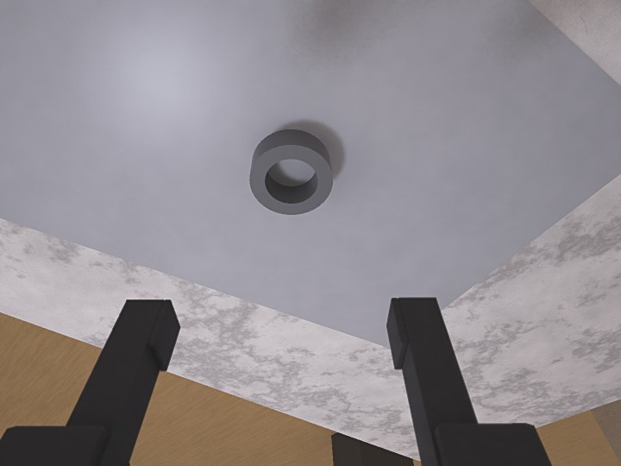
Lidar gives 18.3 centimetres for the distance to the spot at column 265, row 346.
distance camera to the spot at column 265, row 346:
18.3 centimetres
